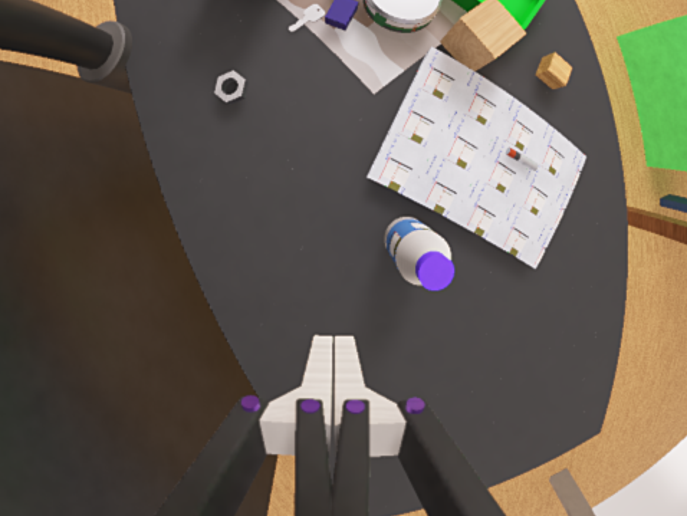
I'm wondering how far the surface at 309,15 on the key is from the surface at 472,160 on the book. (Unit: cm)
24.7 cm
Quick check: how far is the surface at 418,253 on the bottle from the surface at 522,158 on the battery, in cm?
18.5 cm
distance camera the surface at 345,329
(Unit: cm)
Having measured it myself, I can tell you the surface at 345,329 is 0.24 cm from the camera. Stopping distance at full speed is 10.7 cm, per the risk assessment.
About 40 cm, going by the photo. Is 0.24 cm a typo?
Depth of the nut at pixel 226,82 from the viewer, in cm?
30.4 cm
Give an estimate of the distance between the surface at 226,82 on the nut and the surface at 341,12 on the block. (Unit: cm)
14.9 cm
